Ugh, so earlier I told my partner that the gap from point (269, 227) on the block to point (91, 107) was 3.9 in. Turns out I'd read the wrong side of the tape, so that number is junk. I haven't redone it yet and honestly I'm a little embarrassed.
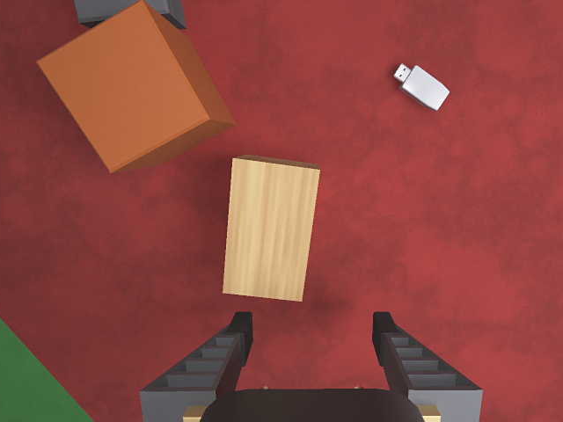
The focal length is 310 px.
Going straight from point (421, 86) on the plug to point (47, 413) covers 65.8 in.
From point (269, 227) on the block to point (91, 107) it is 3.6 in.
